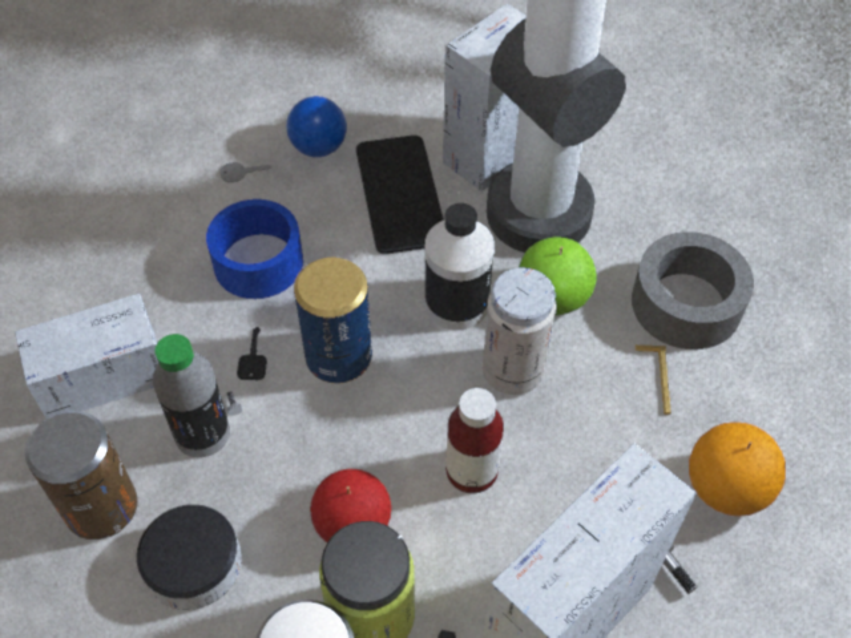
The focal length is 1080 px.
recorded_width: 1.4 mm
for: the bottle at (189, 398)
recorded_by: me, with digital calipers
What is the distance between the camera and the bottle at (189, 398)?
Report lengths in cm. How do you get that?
1.4 mm can't be right, so I'll go by the picture.
Actual size ≈ 5.0 cm
Edges: (162, 405), (217, 384)
Size in pixels = √((217 − 162)² + (405 − 384)²) = 59 px
Depth = focal length × actual size ÷ size in pixels = 1080 × 5.0 ÷ 59 = 91.5 cm
